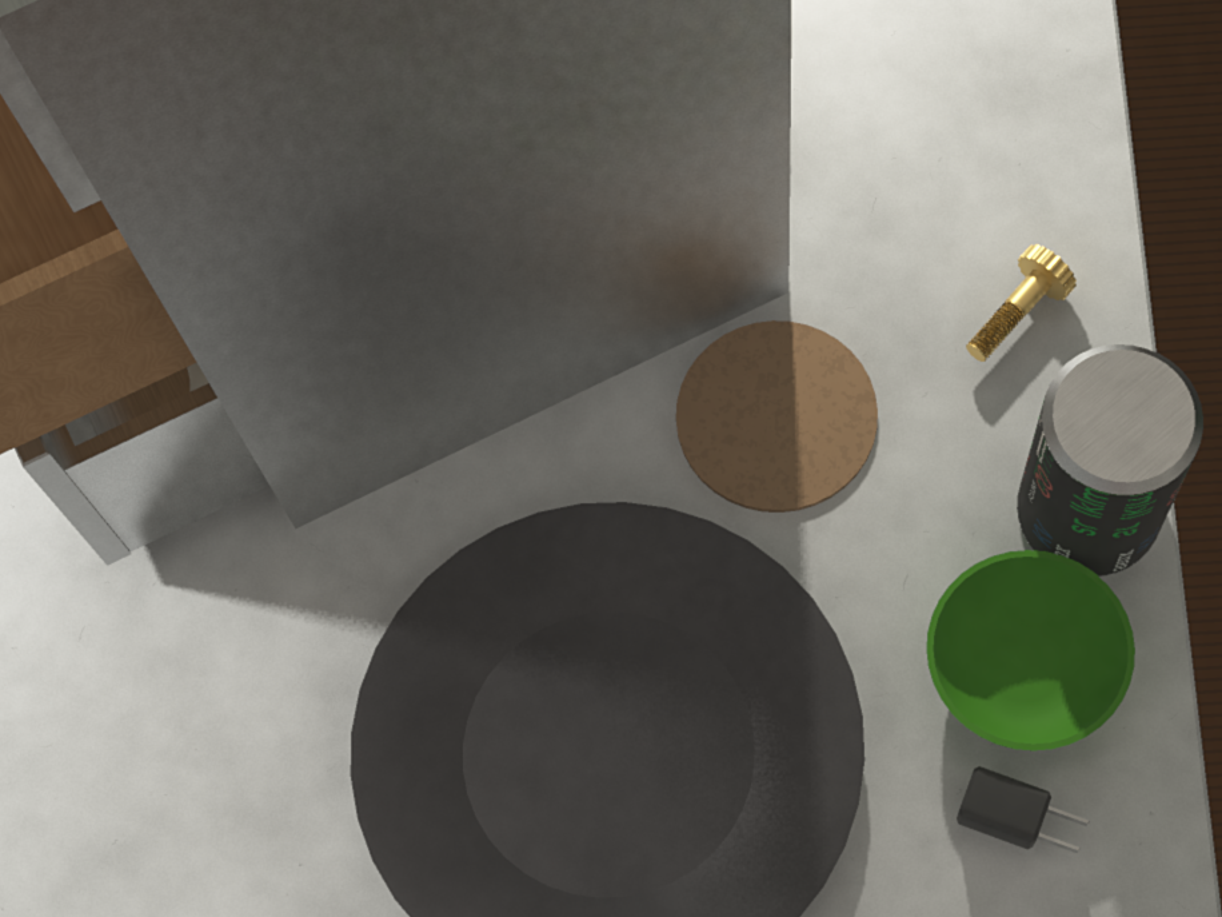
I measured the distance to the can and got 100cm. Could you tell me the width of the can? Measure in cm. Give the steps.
Depth ≈ 100.0 cm (as stated)
Edges: (1036, 428), (1181, 485)
Apparent span = √((1181 - 1036)² + (485 - 428)²) = 156 px
Focal length ≈ 2510 px
Physical span = depth · apparent span / focal length = 100.0 · 156 / 2510 = 6.2 cm
